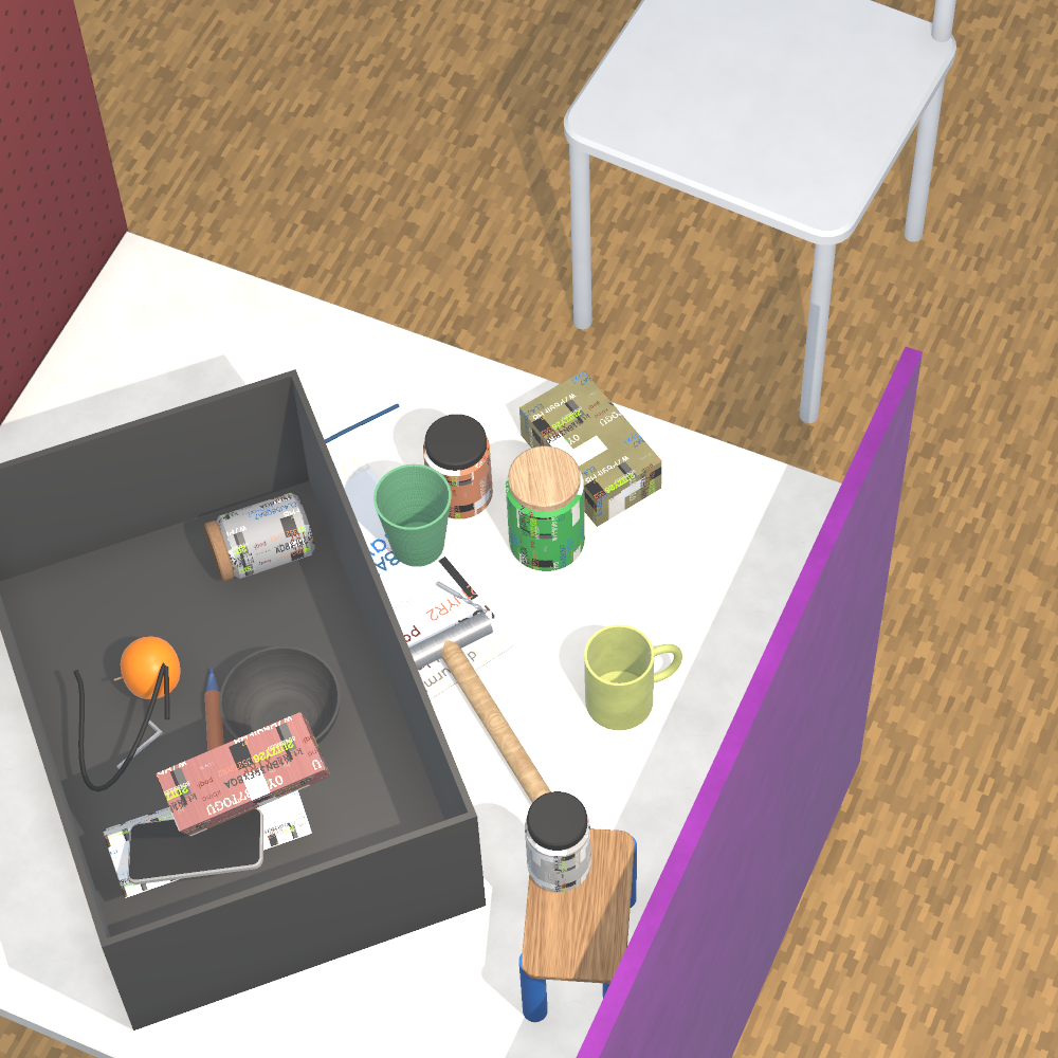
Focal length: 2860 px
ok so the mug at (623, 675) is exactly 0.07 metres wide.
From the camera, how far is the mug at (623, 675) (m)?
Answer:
2.59 metres
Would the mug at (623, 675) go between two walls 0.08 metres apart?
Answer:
yes
